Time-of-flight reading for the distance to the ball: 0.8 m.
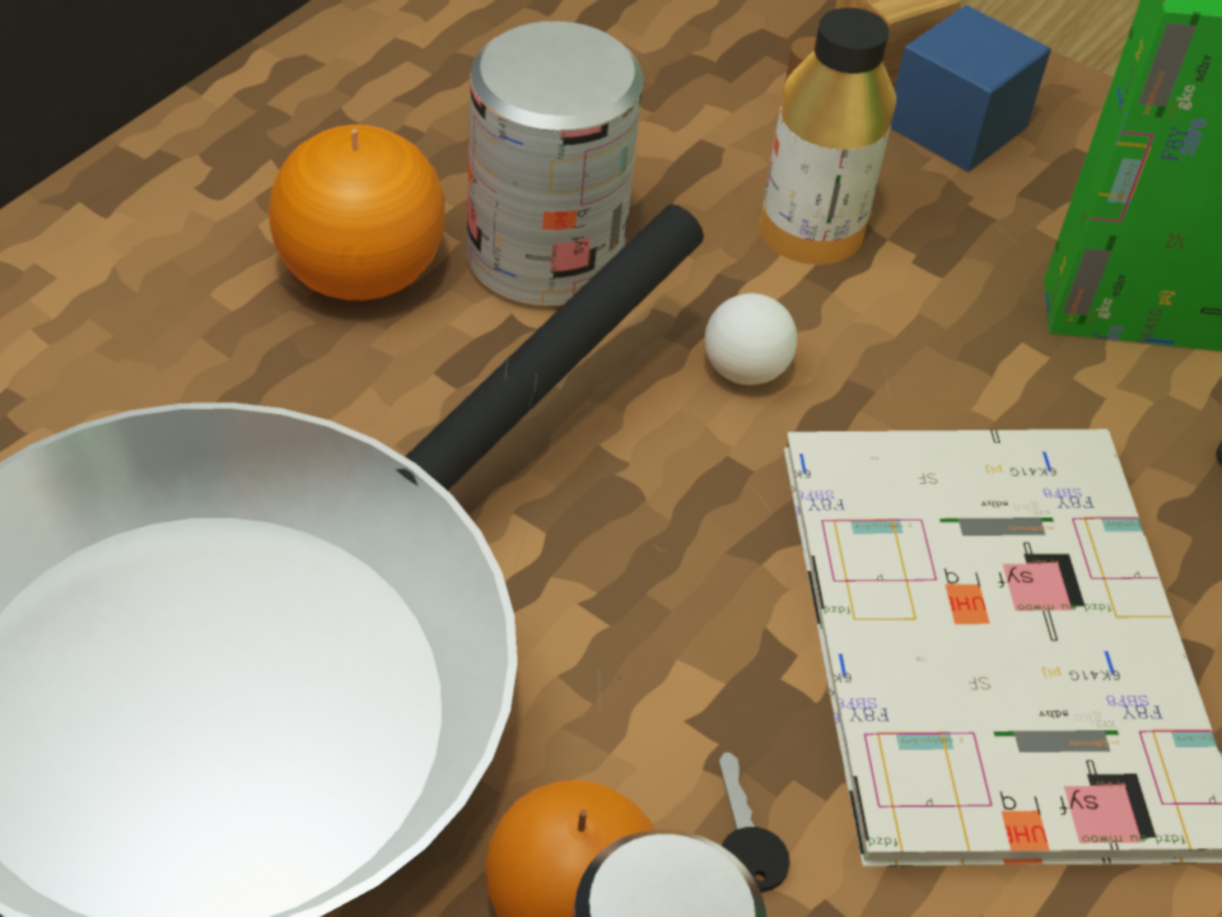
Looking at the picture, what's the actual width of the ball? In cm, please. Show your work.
Distance from the camera ≈ 80.0 cm (as stated)
Edge pixels: (705, 339), (796, 339)
Size in pixels = 796 - 705 = 91 px
Focal length ≈ 1860 px
True size = distance from the camera · size in pixels / focal length = 80.0 · 91 / 1860 = 3.9 cm
